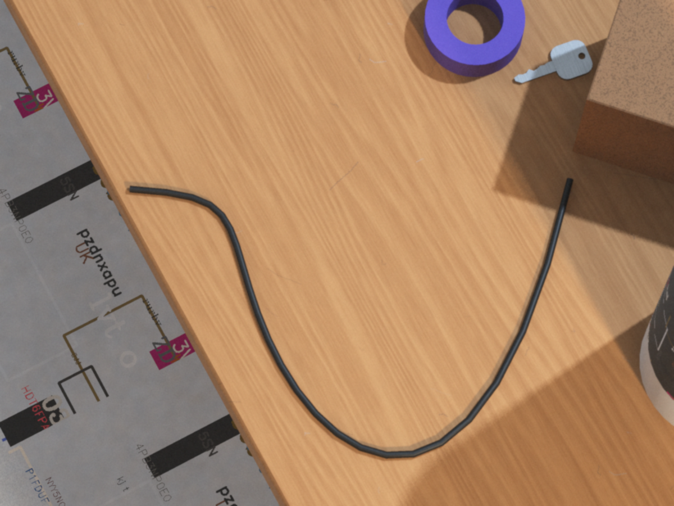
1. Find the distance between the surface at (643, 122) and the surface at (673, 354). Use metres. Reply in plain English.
The 3D distance between the surface at (643, 122) and the surface at (673, 354) comes to 0.14 meters.
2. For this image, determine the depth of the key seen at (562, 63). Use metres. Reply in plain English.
Relative to the camera, the key seen at (562, 63) sits at a depth of 1.66 meters.
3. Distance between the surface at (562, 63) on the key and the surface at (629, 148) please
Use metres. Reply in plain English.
Measured point to point, the surface at (562, 63) on the key and the surface at (629, 148) are 0.08 meters apart.
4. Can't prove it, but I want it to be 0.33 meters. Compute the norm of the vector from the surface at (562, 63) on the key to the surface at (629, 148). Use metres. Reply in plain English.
Going straight from the surface at (562, 63) on the key to the surface at (629, 148) covers 0.08 meters.
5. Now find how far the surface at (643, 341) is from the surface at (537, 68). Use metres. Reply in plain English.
Between the surface at (537, 68) and the surface at (643, 341), the distance is 0.17 meters.
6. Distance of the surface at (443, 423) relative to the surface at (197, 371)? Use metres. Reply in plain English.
Measured in 3D, the distance from the surface at (197, 371) to the surface at (443, 423) is 0.67 meters.
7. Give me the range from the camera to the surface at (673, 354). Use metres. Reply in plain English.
In camera coordinates, the surface at (673, 354) has a depth of 1.51 meters.
